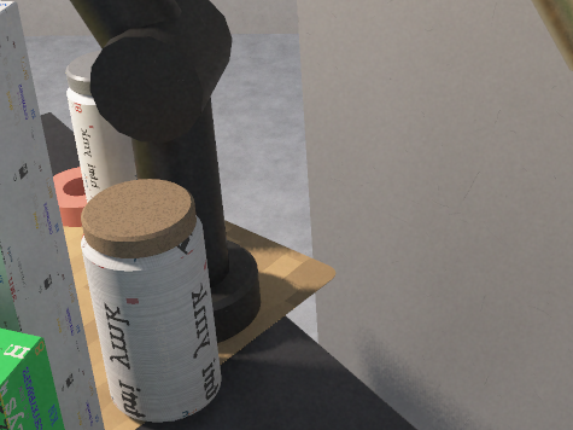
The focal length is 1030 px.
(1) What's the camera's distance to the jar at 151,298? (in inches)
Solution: roughly 23.4 inches
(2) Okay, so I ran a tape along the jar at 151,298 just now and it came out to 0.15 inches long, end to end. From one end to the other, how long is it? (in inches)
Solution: It looks closer to 6 inches, so I'd double-check that 0.15 inches.
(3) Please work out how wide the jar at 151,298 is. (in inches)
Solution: roughly 2.8 inches
